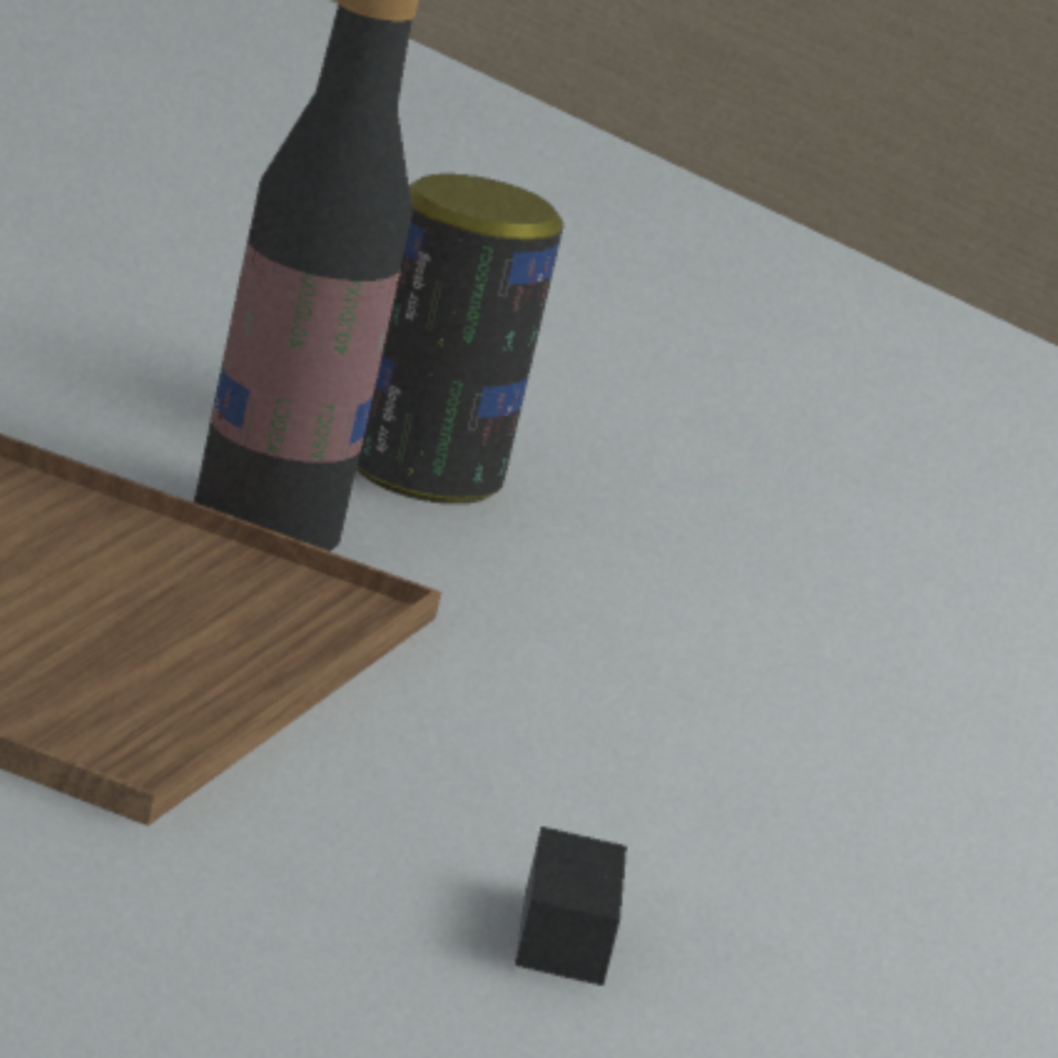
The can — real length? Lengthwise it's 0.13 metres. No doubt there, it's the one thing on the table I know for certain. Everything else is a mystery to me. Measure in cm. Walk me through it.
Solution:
Real size = 13.0 cm (your figure)
There's nothing to calculate: the length is 13.0 cm.
